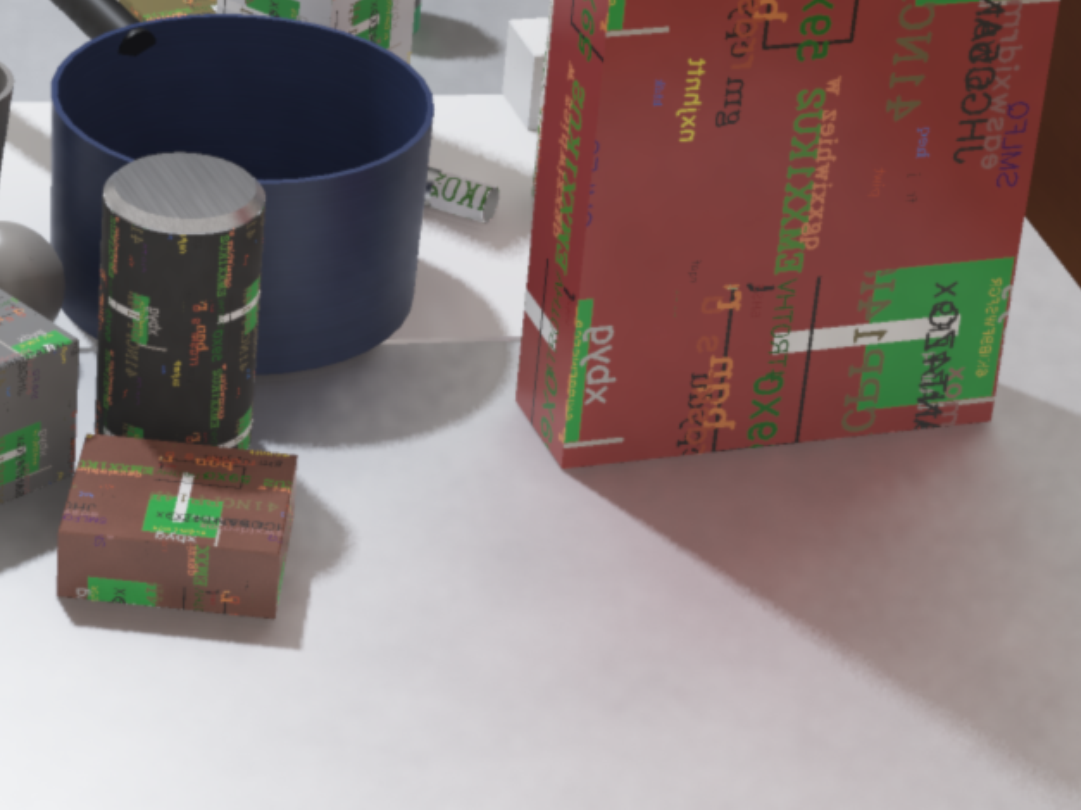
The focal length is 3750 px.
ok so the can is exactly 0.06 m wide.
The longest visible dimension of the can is 0.11 m.
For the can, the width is 0.06 m.
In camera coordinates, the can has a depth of 1.42 m.
